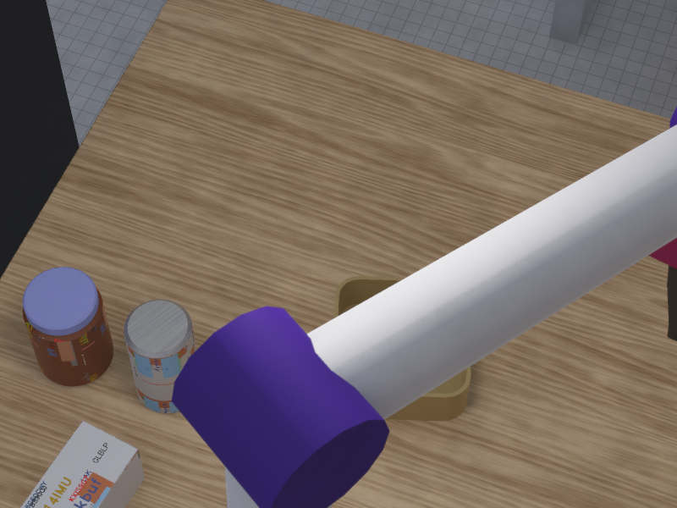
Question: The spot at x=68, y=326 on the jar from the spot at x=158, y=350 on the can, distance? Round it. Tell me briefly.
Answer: 0.1 m

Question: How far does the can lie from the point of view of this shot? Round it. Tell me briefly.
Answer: It's roughly 1.5 m from the lens.

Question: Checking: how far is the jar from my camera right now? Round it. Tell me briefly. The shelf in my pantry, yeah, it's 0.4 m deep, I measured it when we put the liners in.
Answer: I'd estimate 1.5 m.

